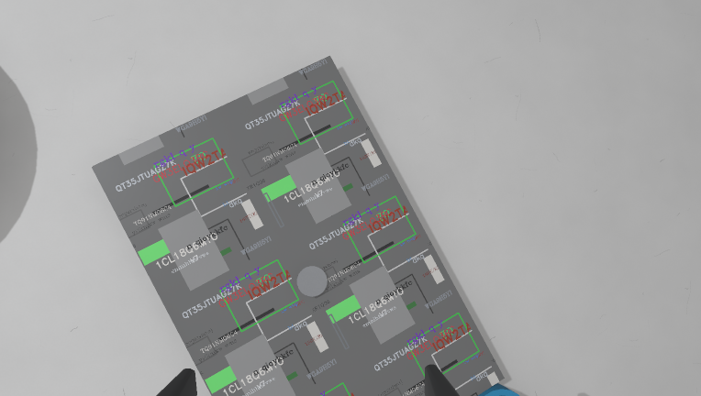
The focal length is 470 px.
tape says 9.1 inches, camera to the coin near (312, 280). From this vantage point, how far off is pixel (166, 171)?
Around 9 inches.
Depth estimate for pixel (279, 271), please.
Around 9.1 inches.
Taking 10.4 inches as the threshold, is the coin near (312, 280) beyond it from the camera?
No.
